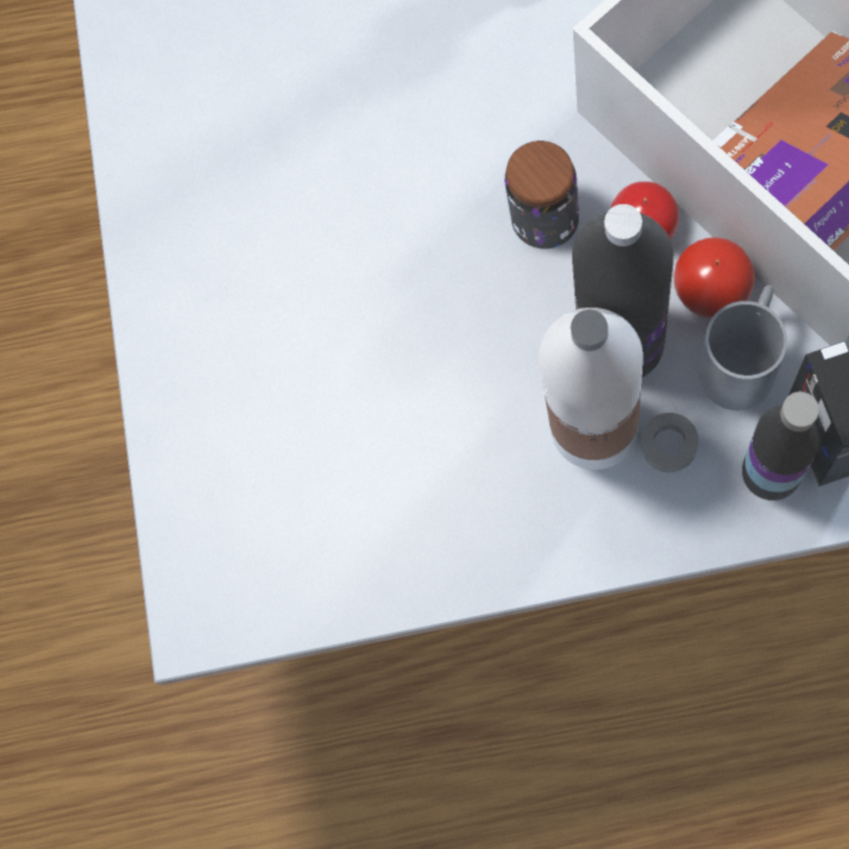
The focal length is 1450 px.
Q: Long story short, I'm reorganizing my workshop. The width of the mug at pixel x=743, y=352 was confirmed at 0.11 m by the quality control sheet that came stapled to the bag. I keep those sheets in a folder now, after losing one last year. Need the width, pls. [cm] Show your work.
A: Real span = 11.0 cm (as stated)
Answer: 11.0 cm
